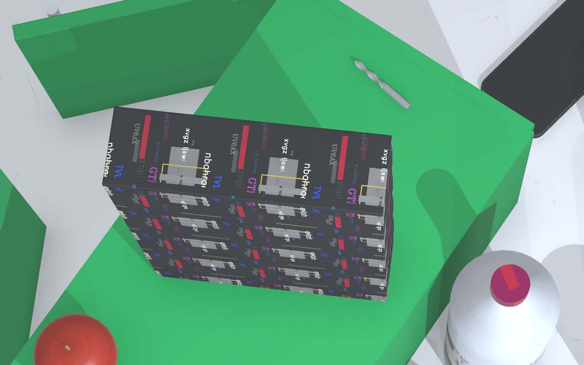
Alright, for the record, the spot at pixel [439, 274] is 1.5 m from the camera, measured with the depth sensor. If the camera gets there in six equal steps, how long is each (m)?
That would be 0.25 m.

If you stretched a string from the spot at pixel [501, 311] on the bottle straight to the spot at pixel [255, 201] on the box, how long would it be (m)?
0.3 m

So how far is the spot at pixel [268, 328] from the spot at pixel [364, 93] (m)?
Straight line: 0.21 m.

